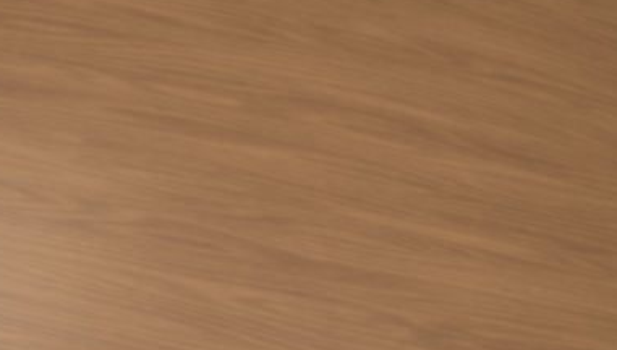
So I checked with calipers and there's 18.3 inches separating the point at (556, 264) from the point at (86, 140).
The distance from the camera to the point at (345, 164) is 25.5 inches.
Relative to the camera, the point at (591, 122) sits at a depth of 28.4 inches.
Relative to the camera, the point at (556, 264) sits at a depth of 25.7 inches.
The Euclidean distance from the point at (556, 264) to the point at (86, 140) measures 18.3 inches.
